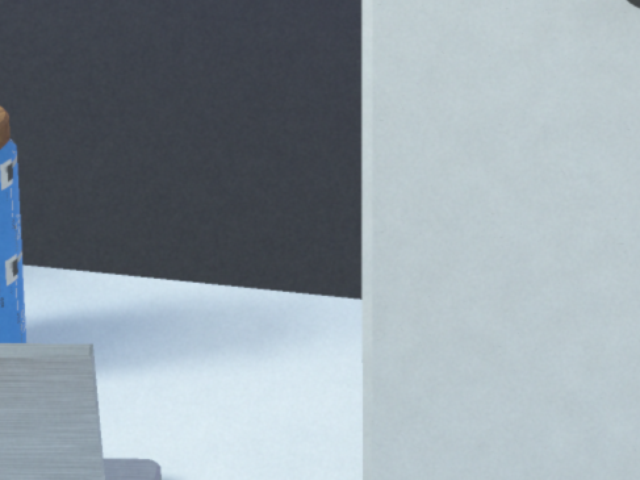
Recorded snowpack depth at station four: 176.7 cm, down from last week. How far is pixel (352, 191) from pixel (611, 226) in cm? about 263.4 centimetres
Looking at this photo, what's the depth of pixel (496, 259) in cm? about 110.7 centimetres
